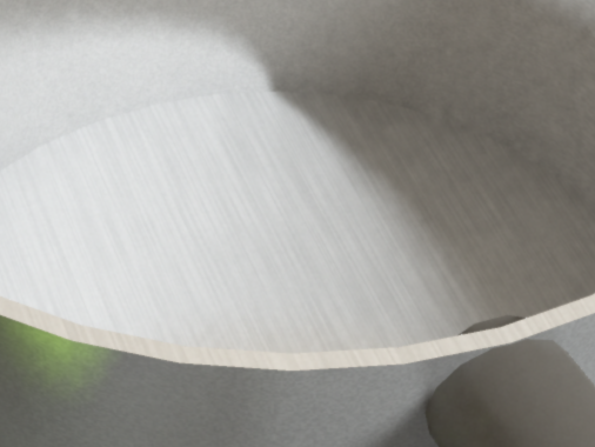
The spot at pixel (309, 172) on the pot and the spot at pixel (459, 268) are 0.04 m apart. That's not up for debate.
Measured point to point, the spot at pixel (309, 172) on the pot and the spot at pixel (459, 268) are 0.04 m apart.
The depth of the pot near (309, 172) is 0.39 m.
